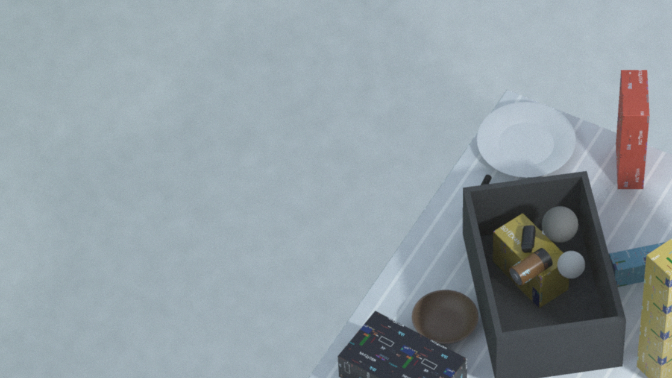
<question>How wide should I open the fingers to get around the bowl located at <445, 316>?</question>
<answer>10 cm.</answer>
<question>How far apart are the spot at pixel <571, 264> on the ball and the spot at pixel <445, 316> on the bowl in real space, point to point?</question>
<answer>22 cm.</answer>
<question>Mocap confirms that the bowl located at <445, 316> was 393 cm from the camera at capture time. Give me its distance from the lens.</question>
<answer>393 cm.</answer>
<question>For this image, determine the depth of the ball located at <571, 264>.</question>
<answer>386 cm.</answer>
